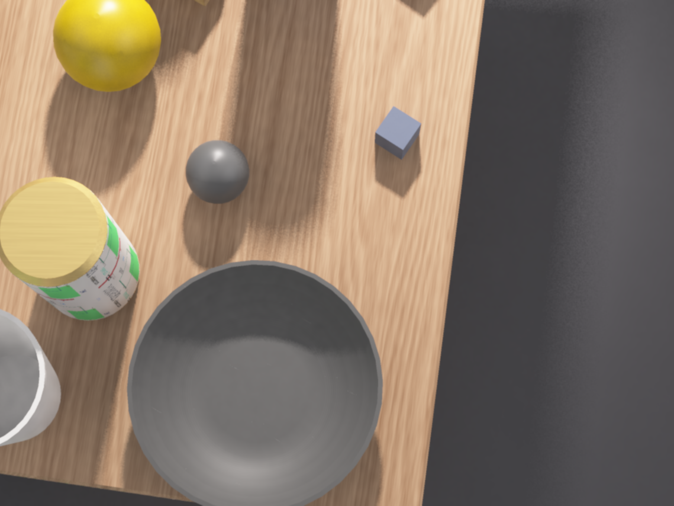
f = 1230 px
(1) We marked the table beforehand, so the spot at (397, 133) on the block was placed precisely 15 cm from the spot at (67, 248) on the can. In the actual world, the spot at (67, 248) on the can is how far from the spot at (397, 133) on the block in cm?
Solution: 15
